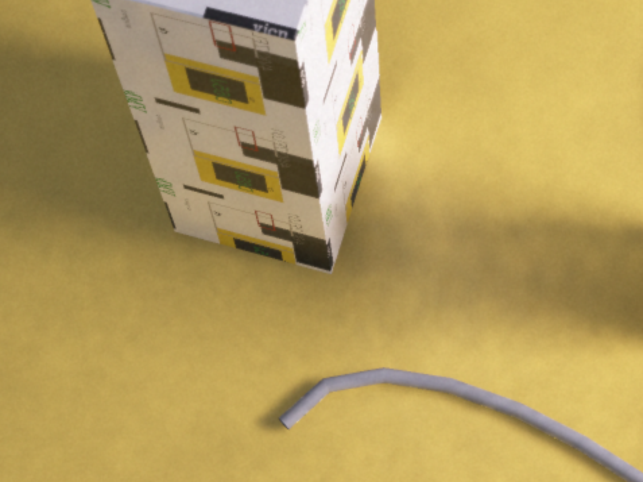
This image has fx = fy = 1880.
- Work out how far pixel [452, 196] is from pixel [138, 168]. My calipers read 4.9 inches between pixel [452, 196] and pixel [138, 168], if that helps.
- 4.9 inches.
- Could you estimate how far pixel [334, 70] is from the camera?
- 24 inches.
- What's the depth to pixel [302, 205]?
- 25.9 inches.
